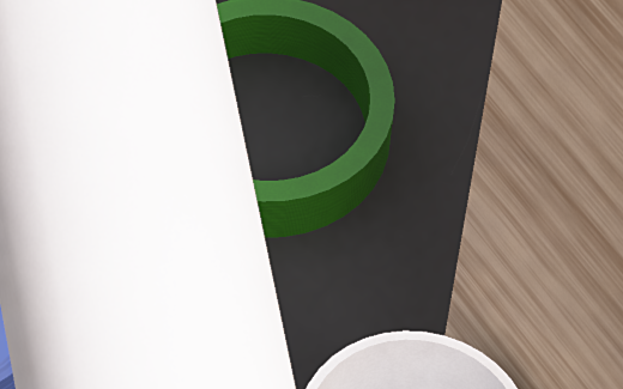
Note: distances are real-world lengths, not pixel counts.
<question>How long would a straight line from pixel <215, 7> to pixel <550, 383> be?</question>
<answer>0.307 metres</answer>
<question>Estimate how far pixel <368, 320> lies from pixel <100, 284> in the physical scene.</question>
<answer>0.454 metres</answer>
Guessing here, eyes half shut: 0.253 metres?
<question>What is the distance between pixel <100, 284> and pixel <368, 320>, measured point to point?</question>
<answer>0.454 metres</answer>
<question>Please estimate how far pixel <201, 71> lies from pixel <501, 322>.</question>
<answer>0.321 metres</answer>
